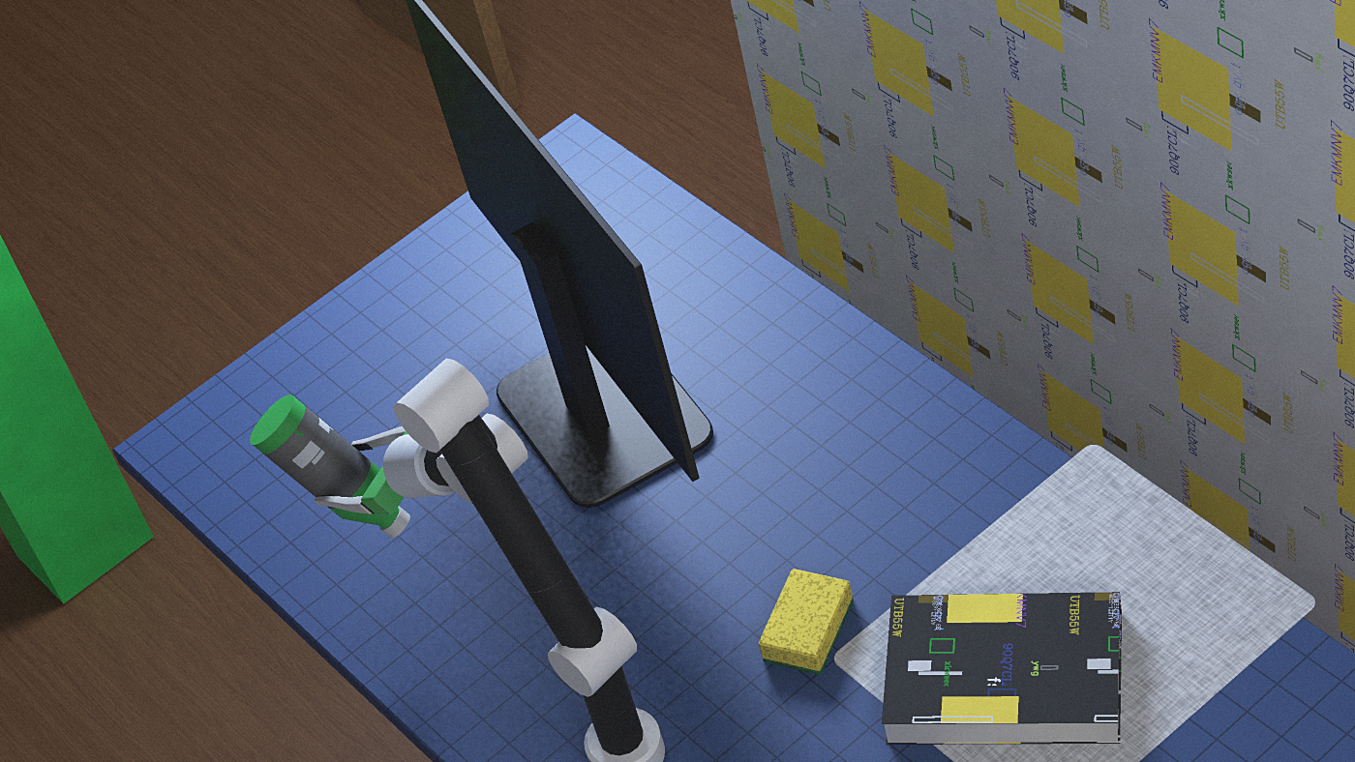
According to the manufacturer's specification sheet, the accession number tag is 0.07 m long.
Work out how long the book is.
My estimate is 0.22 m.
